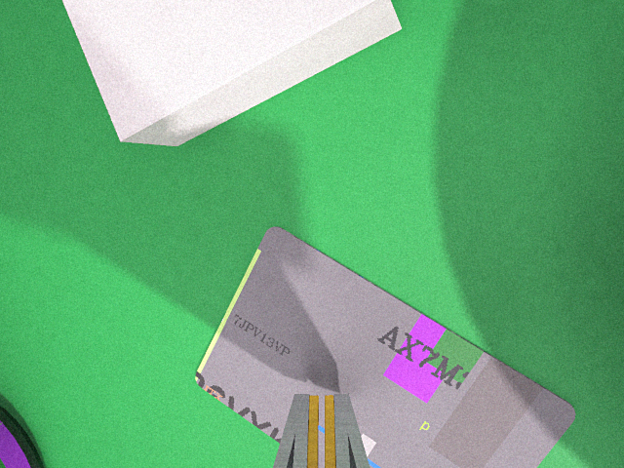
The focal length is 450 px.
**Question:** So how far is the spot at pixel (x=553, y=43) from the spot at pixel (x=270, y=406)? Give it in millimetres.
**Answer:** 113

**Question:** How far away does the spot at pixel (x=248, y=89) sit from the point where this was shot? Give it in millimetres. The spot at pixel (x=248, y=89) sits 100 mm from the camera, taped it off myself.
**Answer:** 100

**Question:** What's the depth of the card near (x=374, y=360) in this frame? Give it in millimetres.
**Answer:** 112

